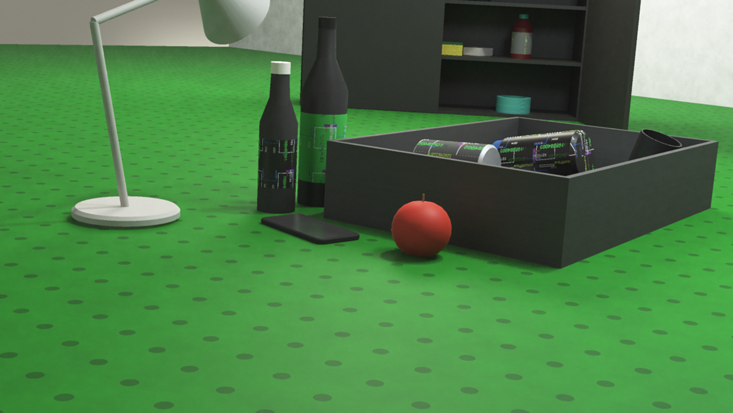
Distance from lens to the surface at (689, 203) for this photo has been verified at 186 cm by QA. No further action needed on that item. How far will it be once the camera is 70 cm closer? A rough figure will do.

That would be 116 cm.

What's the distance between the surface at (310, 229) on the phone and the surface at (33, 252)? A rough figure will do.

It comes to 42 cm.

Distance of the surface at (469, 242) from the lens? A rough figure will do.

153 cm from the camera.

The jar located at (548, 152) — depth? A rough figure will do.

It's 164 cm away.

